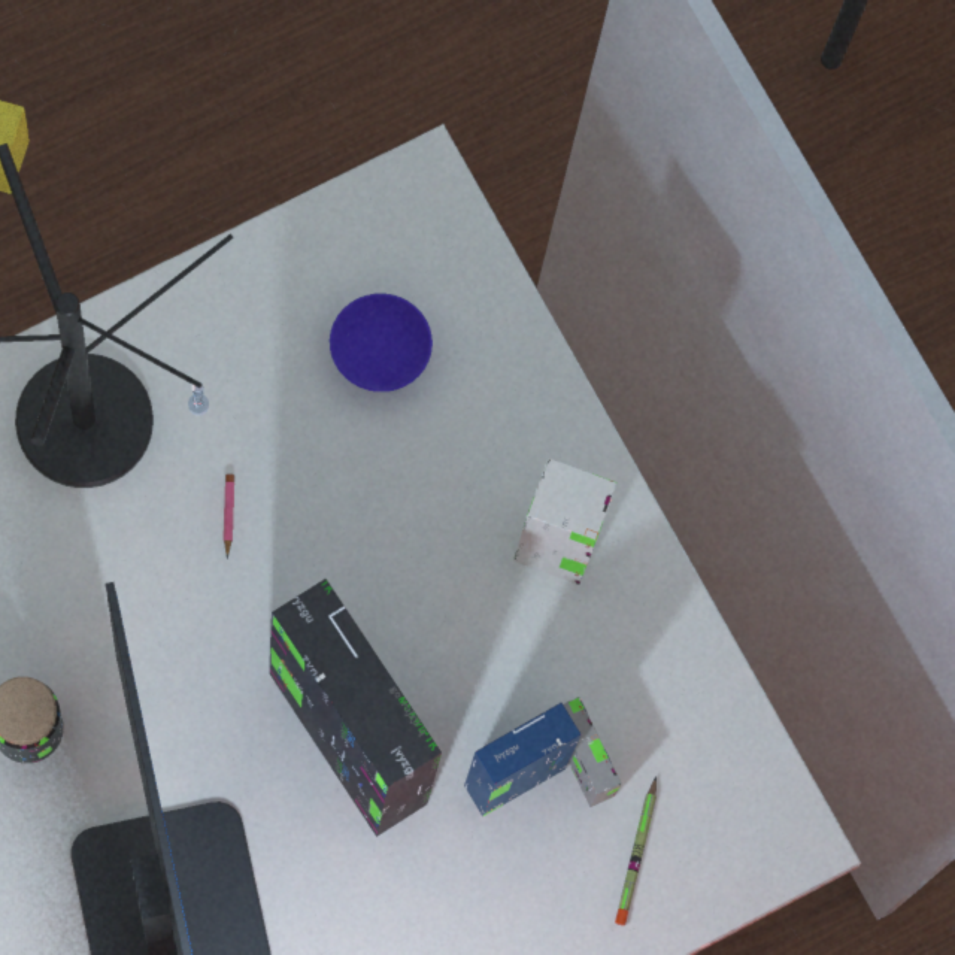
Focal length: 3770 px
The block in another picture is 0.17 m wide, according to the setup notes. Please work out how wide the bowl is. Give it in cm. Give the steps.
Depth: about 378.0 cm
Endpoints: (330, 342), (431, 342)
Size in the image = 431 - 330 = 101 px
Actual size = depth * size in the image / focal length = 378.0 * 101 / 3770 = 10.1 cm
